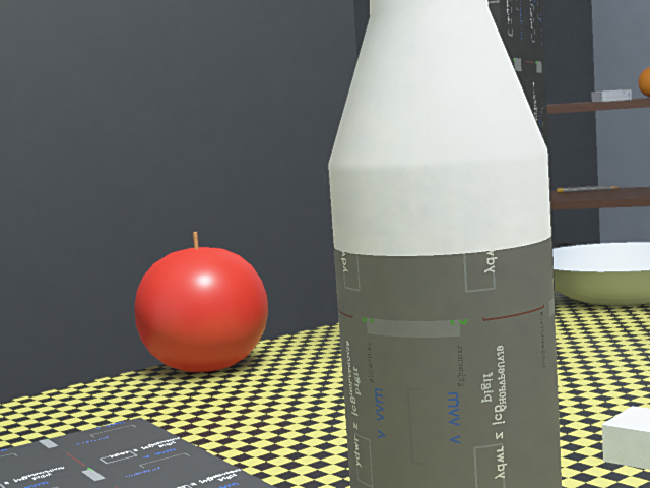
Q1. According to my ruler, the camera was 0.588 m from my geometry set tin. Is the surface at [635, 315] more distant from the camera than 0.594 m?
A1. yes

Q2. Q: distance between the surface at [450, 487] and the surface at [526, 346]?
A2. 0.041 m

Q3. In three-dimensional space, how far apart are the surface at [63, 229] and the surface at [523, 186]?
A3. 0.755 m

